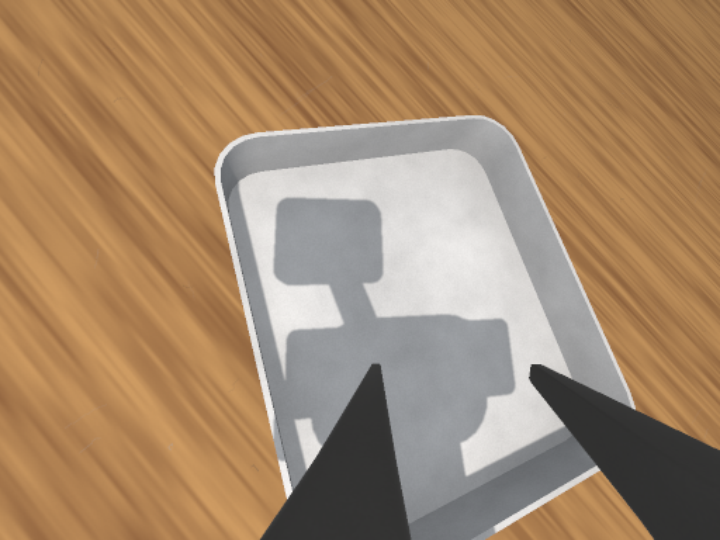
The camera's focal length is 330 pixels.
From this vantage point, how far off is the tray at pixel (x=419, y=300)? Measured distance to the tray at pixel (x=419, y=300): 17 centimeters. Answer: 17 centimeters
